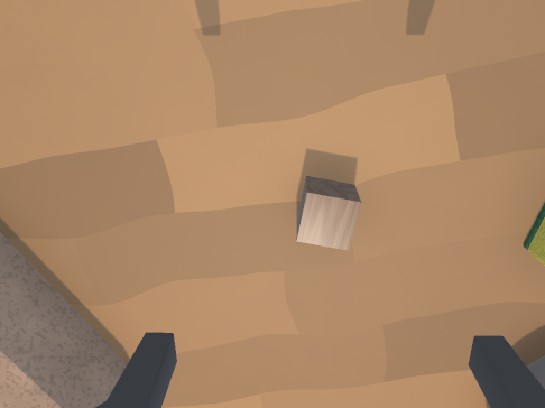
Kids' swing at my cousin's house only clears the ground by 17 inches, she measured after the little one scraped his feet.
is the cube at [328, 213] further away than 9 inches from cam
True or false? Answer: True
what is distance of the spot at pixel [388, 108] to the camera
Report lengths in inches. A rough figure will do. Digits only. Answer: 11
